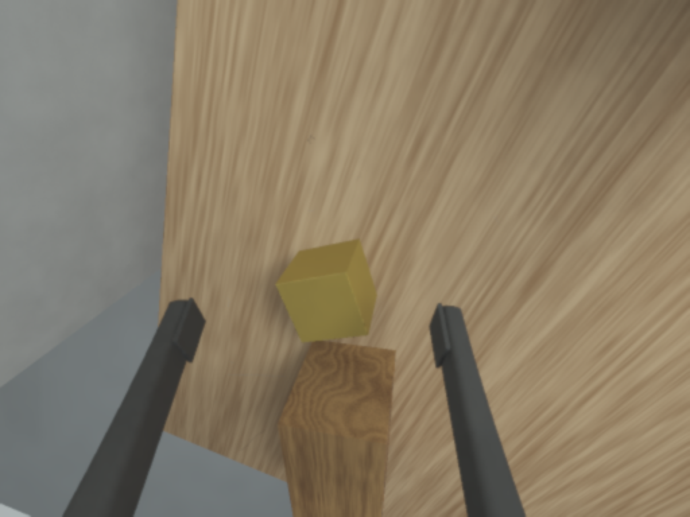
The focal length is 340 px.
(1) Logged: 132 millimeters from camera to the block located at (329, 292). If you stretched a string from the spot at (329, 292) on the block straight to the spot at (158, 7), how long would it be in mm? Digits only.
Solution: 280
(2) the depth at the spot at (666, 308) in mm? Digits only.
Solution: 139
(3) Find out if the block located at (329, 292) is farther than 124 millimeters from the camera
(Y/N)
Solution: Y.
